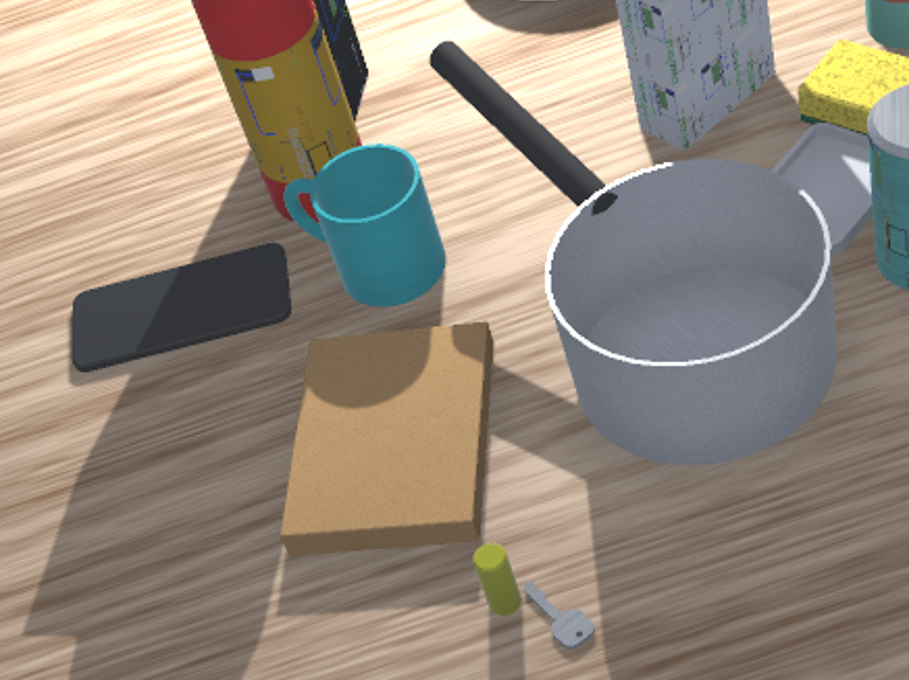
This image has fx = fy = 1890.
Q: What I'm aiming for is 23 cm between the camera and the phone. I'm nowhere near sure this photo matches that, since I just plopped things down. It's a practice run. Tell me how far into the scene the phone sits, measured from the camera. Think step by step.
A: Real size ≈ 15.9 cm
Opposite edges: (73, 334), (288, 279)
Apparent size = √((288 − 73)² + (334 − 279)²) = 222 px
Depth = focal length × real size ÷ apparent size = 1890 × 15.9 ÷ 222 = 135.4 cm
